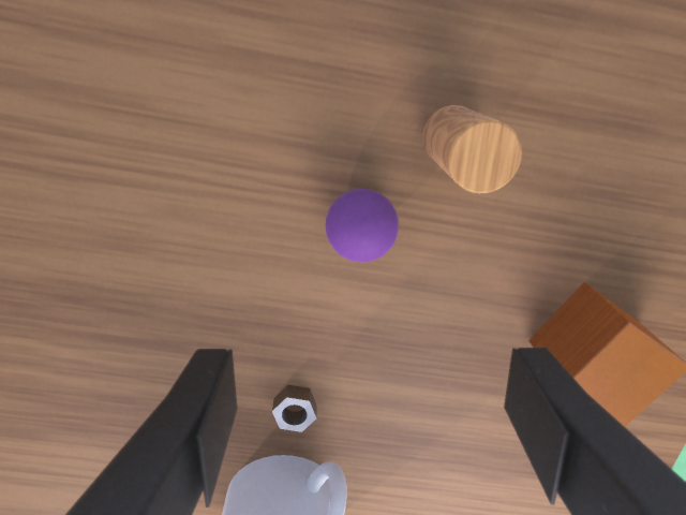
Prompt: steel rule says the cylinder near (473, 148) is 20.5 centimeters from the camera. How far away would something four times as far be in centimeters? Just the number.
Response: 82

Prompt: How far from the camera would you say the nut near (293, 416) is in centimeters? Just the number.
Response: 32

